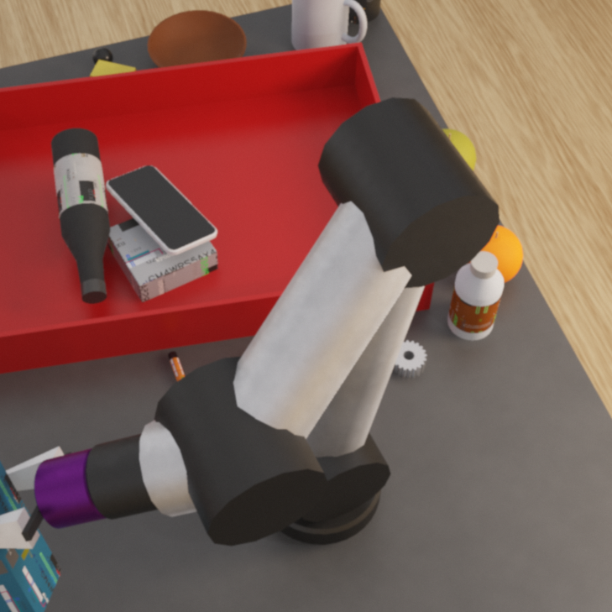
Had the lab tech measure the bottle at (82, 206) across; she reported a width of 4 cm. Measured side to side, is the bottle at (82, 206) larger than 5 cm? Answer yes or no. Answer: no
